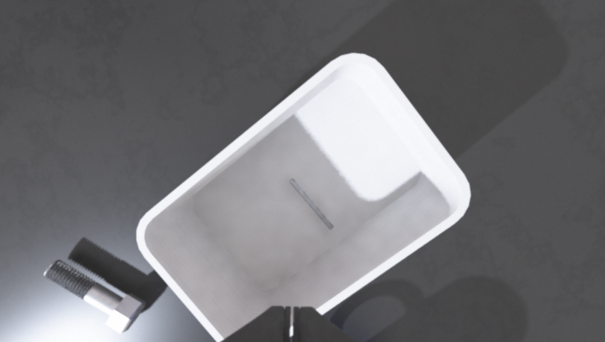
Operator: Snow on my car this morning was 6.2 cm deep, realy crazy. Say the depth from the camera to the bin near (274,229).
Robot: Approximately 26.8 cm.
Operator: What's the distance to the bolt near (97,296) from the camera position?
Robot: Approximately 26.8 cm.
